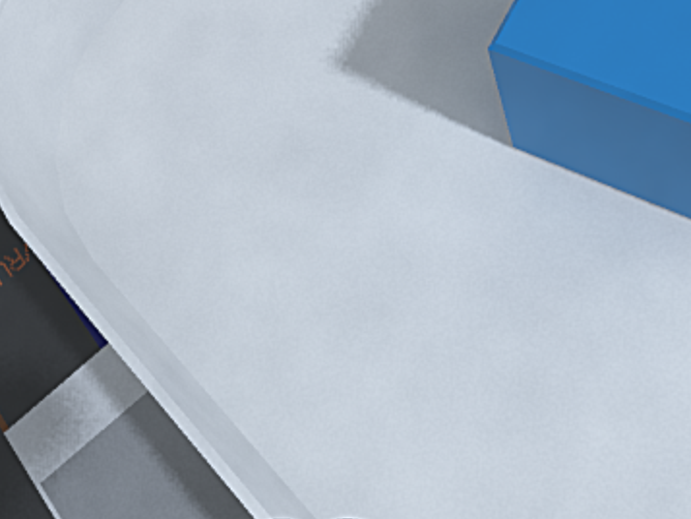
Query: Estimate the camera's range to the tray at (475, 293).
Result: Depth: 24 cm.
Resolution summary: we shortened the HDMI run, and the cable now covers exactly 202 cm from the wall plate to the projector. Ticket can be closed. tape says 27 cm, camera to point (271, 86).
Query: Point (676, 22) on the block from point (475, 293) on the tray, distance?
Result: 8 cm
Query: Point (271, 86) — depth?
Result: 27 cm, as you mentioned.
